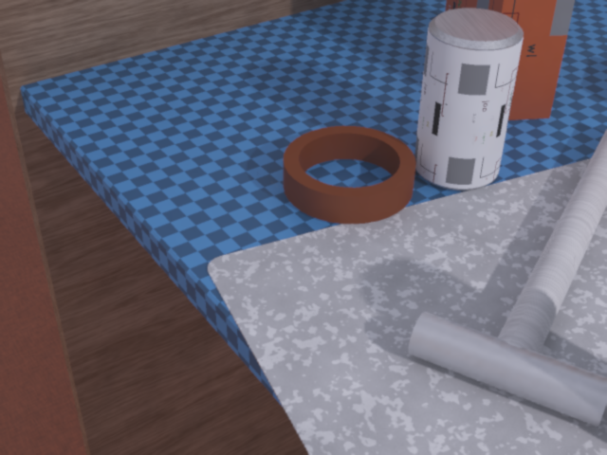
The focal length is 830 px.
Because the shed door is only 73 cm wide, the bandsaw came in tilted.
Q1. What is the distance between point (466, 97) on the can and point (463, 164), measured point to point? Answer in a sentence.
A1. The direct distance between point (466, 97) on the can and point (463, 164) works out to 5.5 cm.

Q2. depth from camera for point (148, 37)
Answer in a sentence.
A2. The camera is separated from point (148, 37) by 81.7 cm.

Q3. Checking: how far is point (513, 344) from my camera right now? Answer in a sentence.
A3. The distance between the lens and point (513, 344) is 46.8 cm.

